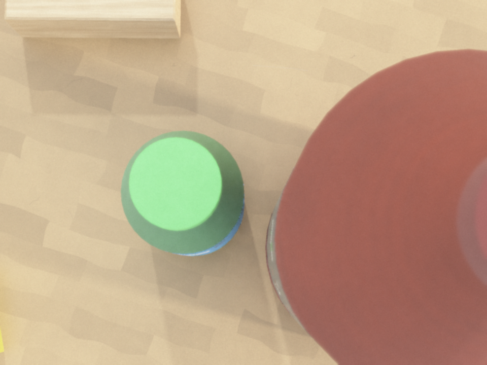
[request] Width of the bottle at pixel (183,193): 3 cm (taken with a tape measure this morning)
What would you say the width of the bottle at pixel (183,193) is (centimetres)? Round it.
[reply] 3 cm
